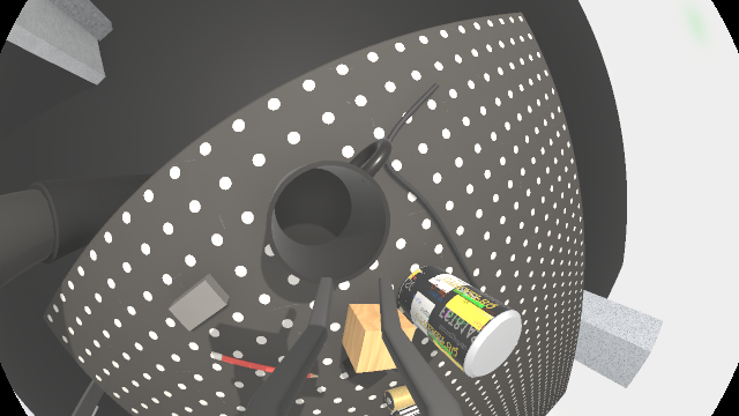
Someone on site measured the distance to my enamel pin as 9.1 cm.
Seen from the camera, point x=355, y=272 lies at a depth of 15.3 cm.
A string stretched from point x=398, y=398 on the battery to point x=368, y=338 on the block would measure 15.4 cm.
